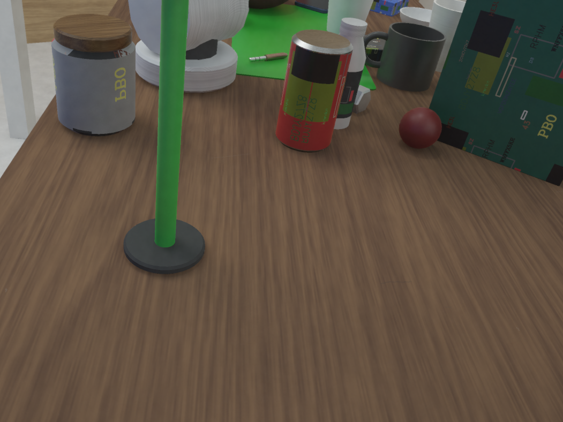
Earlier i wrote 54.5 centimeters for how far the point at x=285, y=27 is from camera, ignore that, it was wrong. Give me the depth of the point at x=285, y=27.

Its depth is about 99.1 centimeters.

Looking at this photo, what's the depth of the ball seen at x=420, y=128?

Looks like 63.9 centimeters.

